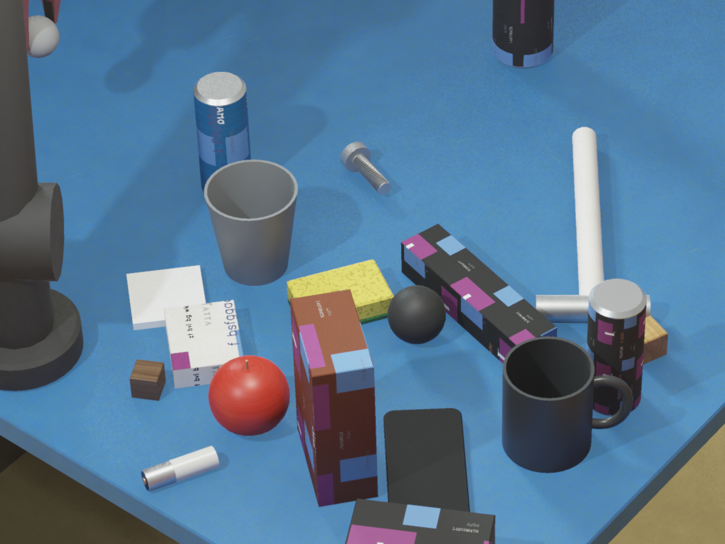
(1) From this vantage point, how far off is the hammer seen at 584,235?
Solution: 2.79 meters
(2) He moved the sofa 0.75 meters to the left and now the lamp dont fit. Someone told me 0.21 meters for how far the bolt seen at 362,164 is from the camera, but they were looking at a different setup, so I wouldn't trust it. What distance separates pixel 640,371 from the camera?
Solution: 2.61 meters
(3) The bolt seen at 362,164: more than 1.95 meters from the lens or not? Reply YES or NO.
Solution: YES
